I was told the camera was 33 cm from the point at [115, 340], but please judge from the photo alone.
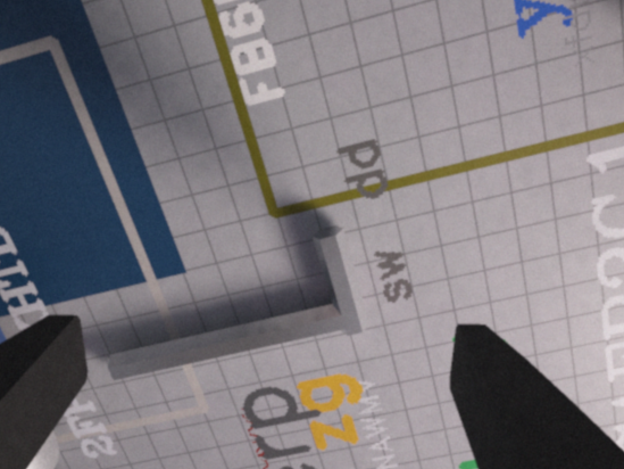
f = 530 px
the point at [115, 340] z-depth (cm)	15
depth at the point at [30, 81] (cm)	13
